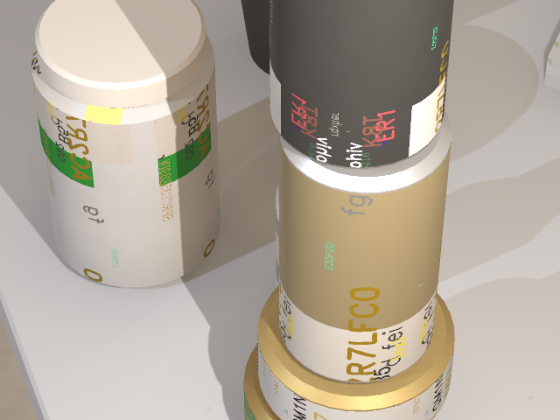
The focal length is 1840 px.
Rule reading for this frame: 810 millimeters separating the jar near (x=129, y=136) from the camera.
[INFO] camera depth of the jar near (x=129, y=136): 810 millimeters
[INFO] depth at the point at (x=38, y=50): 810 millimeters
